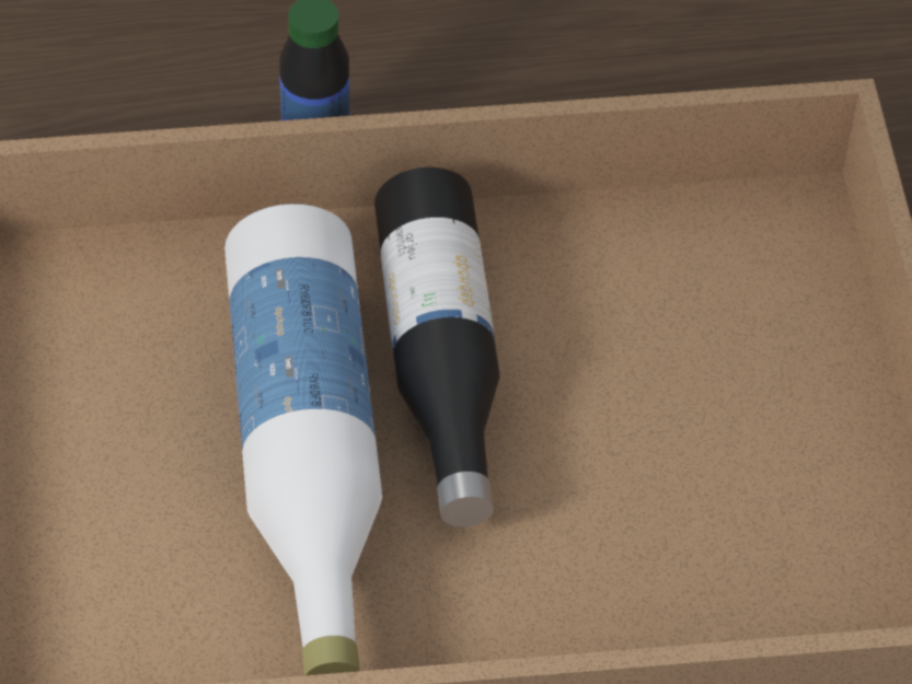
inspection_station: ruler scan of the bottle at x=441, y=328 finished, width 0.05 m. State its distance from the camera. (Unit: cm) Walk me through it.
True span ≈ 5.0 cm (from the question)
Endpoints: (393, 354), (494, 339)
Span in the image = √((494 - 393)² + (354 - 339)²) = 102 px
Focal length ≈ 2890 px
Depth = focal length · true span / span in the image = 2890 · 5.0 / 102 = 141.7 cm
